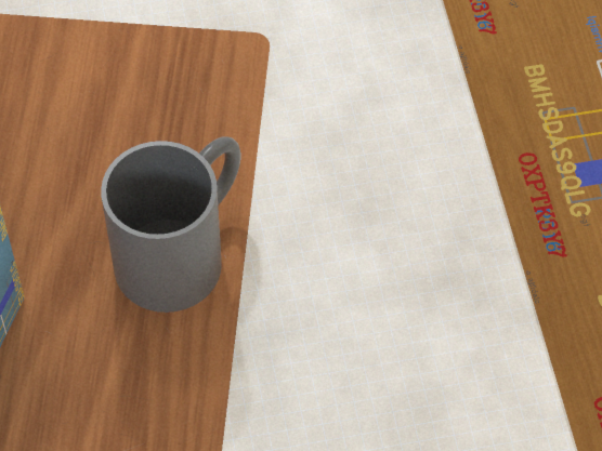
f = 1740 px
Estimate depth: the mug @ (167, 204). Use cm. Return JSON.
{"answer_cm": 109.2}

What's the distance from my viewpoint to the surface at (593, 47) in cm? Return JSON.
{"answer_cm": 230.2}

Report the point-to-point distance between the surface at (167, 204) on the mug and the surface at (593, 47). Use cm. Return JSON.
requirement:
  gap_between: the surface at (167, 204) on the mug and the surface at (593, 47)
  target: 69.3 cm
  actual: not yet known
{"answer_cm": 131.8}

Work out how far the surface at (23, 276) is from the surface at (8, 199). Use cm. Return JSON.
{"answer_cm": 5.9}

